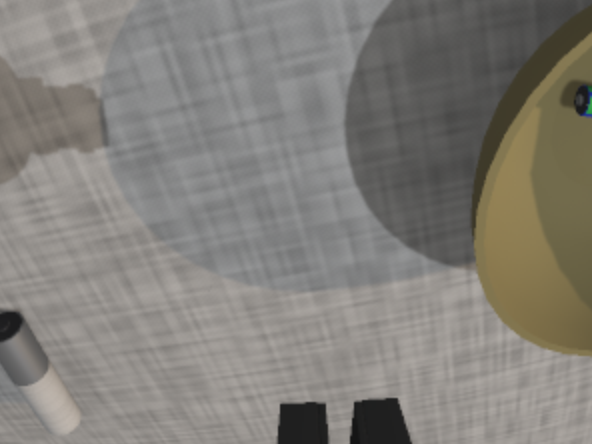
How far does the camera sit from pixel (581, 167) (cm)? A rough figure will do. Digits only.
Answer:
21
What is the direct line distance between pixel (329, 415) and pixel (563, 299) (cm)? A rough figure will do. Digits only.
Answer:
14
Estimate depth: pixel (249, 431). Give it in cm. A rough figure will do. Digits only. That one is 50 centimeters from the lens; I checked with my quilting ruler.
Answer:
50
